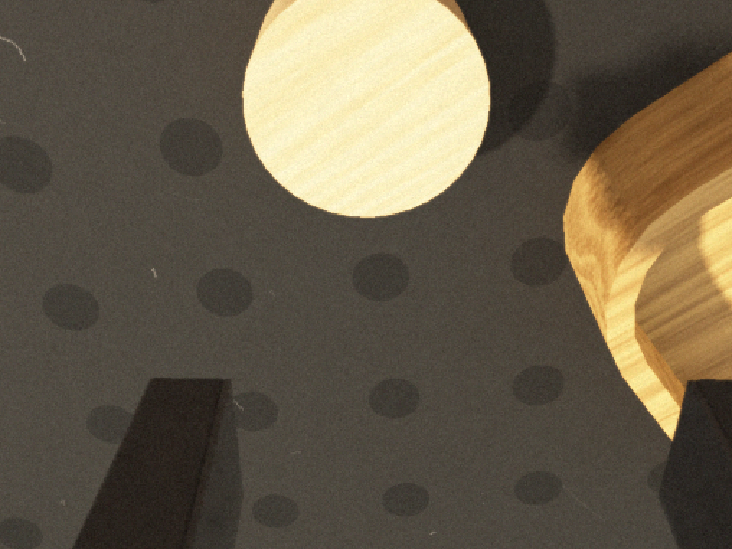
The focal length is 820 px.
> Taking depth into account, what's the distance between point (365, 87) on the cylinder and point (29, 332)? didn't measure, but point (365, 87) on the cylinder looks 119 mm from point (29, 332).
108 mm
